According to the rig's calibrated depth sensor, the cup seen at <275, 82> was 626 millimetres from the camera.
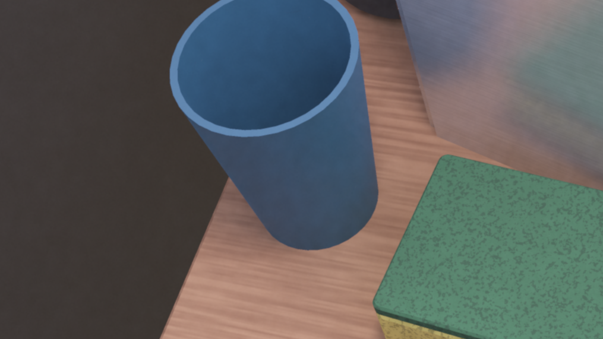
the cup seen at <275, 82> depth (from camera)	626 millimetres
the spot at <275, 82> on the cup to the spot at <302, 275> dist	75 millimetres
